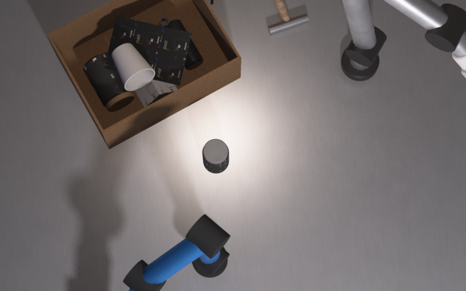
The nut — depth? around 3.06 m
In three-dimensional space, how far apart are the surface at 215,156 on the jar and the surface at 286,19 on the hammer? around 0.45 m
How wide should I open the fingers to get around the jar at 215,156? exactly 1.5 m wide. I think there's been a mix-up: it looks like 0.07 m, not 1.5 m.
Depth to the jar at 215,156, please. around 2.92 m
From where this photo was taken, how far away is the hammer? around 3.1 m
